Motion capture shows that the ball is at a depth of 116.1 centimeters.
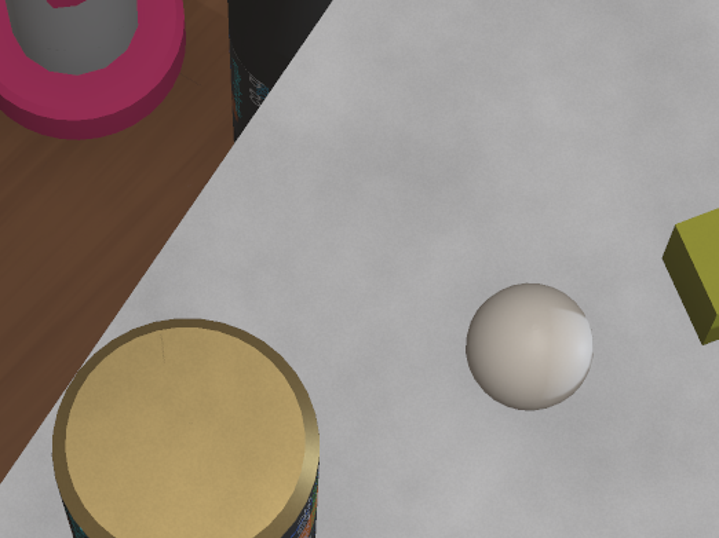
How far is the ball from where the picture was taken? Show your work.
Distance from the camera = 116.1 cm (as stated)
No estimate is needed, so the answer is 116.1 cm.
